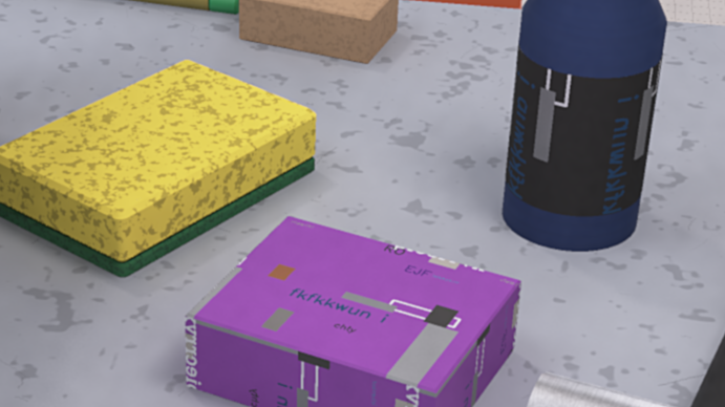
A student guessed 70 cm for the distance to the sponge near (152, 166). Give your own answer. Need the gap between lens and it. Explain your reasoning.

Physical size ≈ 11.6 cm
Opposite edges: (24, 229), (294, 103)
Size in the image = sqrt((294 - 24)^2 + (229 - 103)^2) = 298 px
Focal length ≈ 1730 px
Distance = focal length * physical size / size in the image = 1730 * 11.6 / 298 = 67.3 cm
